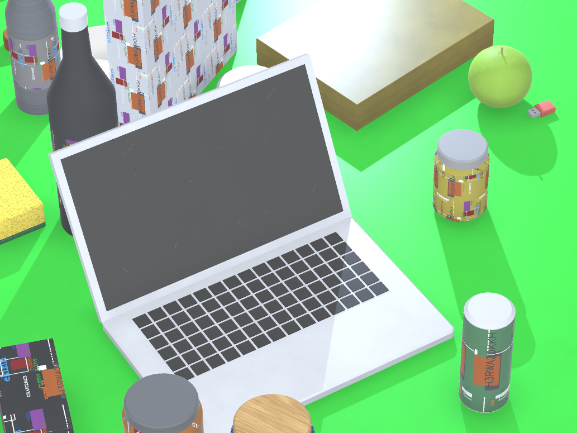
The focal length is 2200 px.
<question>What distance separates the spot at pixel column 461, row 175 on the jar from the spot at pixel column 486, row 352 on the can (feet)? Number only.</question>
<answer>1</answer>
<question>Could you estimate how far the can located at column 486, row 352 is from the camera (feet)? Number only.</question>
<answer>7.4</answer>
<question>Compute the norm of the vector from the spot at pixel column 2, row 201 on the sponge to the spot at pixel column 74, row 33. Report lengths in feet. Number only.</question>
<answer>0.9</answer>
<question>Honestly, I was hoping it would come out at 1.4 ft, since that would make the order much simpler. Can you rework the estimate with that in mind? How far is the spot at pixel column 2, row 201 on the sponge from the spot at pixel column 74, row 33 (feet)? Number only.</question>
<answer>0.9</answer>
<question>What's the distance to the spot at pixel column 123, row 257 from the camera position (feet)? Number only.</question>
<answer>7.9</answer>
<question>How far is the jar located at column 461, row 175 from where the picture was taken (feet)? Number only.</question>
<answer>8.1</answer>
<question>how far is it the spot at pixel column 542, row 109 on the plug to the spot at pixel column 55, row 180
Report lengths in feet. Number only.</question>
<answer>1.9</answer>
